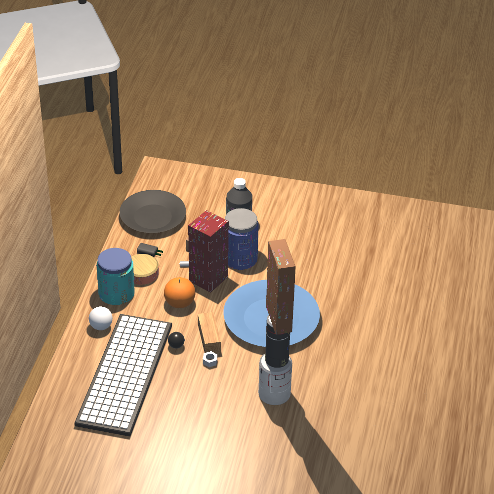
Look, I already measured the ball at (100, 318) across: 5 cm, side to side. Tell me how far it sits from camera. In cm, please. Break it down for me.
Real size = 5.0 cm (as stated)
Edges: (89, 318), (112, 318)
Apparent size = 112 − 89 = 23 px
Focal length ≈ 1410 px
Depth = focal length × real size / apparent size = 1410 × 5.0 / 23 = 306.5 cm
